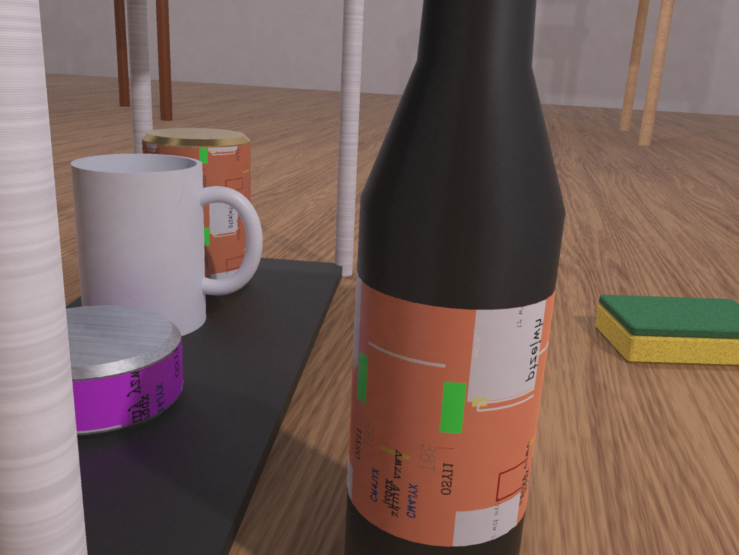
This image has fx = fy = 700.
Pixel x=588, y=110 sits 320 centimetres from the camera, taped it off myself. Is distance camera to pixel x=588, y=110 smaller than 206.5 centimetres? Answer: no
